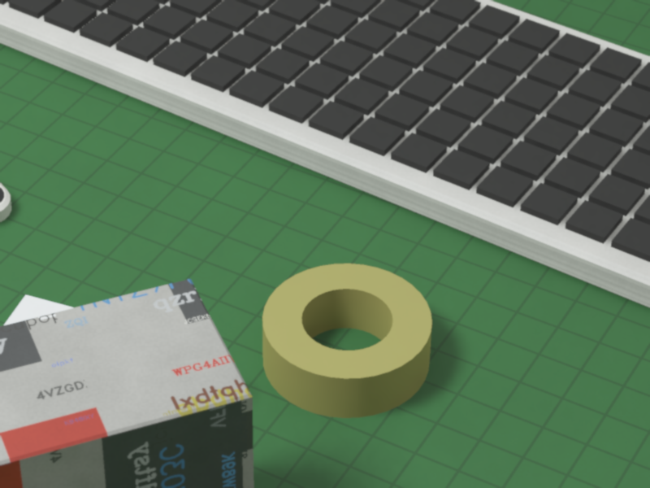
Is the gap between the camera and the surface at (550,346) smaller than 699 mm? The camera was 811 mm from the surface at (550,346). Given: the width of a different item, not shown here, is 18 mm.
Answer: no
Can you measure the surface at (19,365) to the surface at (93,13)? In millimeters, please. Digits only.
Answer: 331
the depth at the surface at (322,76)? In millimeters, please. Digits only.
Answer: 917
